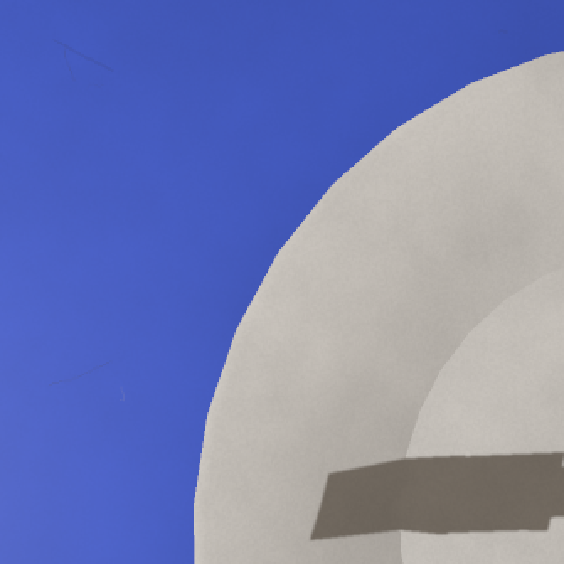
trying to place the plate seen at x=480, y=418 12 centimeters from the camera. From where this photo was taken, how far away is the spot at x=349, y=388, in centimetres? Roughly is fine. Somewhere near 20 centimeters.
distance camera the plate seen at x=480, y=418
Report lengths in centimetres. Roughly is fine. The depth is 21 centimeters.
